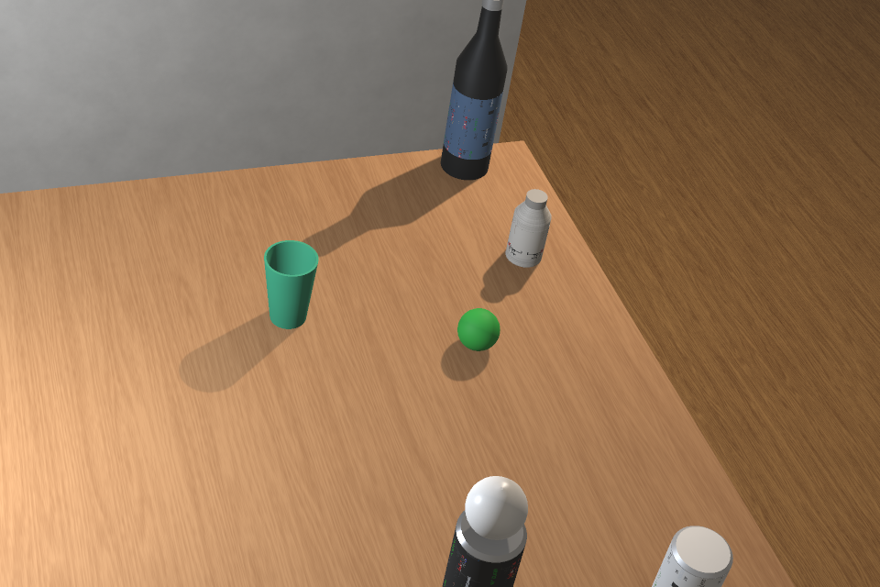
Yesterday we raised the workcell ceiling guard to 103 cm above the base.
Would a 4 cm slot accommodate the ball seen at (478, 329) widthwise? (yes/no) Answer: No
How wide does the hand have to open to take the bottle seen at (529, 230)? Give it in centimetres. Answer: 5
